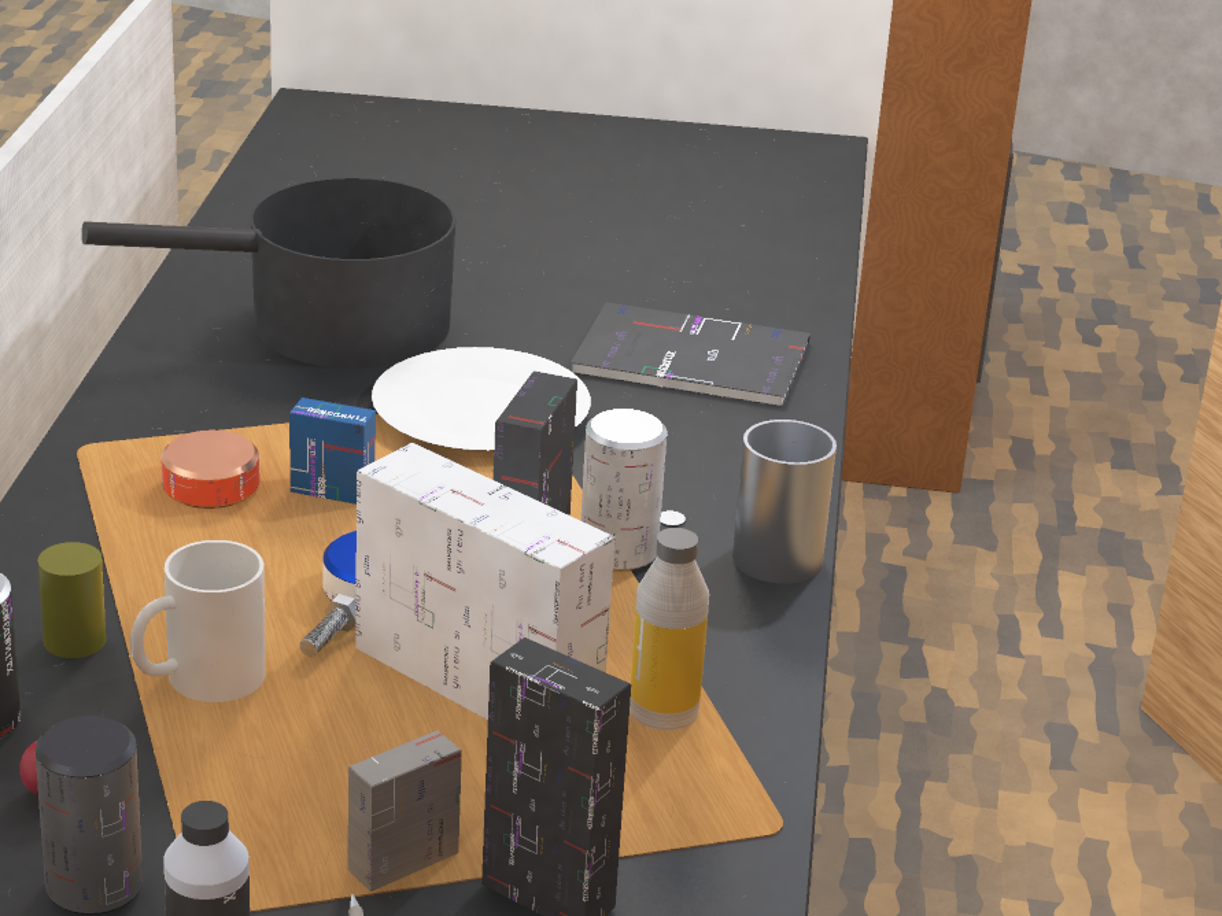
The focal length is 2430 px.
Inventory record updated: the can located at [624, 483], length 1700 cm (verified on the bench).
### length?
That 1700 cm doesn't fit this picture. I'd estimate 13 cm.

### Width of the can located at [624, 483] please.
approx. 6 cm

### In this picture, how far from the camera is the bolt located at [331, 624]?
approx. 191 cm

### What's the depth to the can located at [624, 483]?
approx. 197 cm

